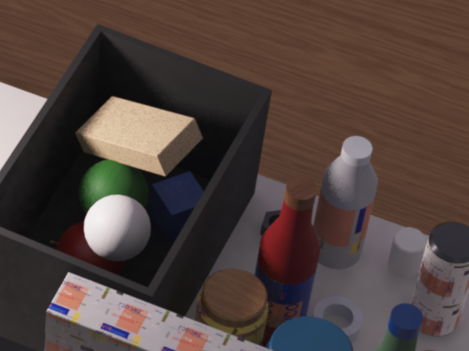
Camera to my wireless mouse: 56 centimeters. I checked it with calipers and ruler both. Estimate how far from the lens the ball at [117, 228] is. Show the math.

Physical size ≈ 6.5 cm
Edges: (84, 228), (150, 228)
Size in the image = 150 - 84 = 66 px
Focal length ≈ 2300 px
Depth = focal length * physical size / size in the image = 2300 * 6.5 / 66 = 226.5 cm
